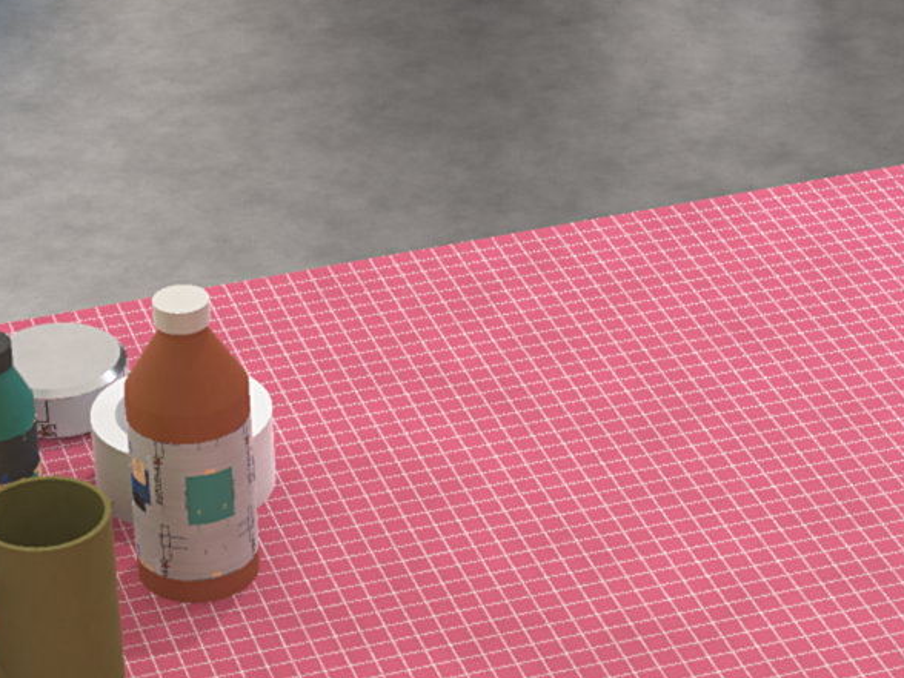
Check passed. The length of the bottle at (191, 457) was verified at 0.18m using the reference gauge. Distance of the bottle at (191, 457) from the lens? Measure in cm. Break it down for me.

Physical size ≈ 18.0 cm, as given
Opposite edges: (178, 285), (203, 602)
Apparent size = √((203 − 178)² + (602 − 285)²) = 318 px
Focal length ≈ 3240 px
Depth = focal length × physical size / apparent size = 3240 × 18.0 / 318 = 183.4 cm
